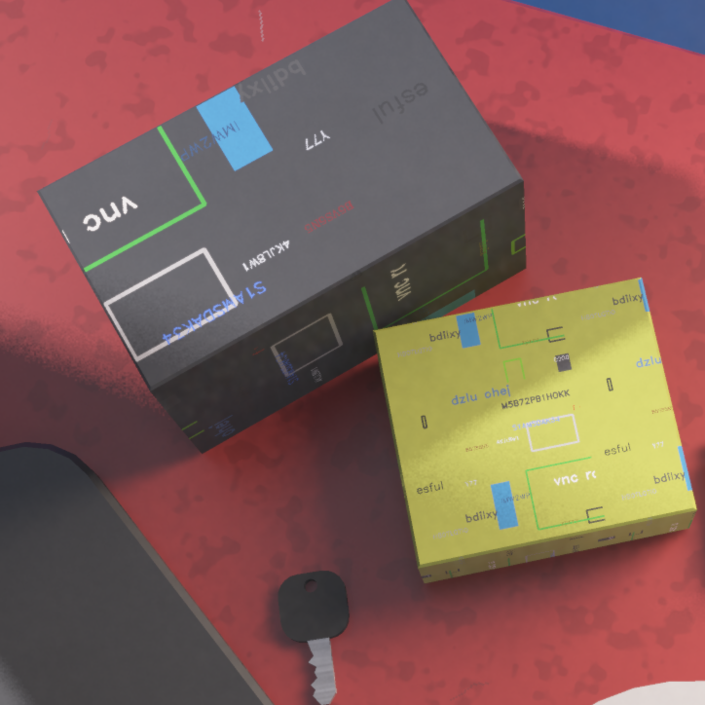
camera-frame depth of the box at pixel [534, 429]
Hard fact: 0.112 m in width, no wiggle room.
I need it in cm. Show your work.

True size = 11.2 cm (given)
Edge pixels: (396, 457), (671, 402)
Apparent size = √((671 − 396)² + (457 − 402)²) = 280 px
Focal length ≈ 1740 px
Distance from the camera = focal length × true size ÷ apparent size = 1740 × 11.2 ÷ 280 = 69.6 cm
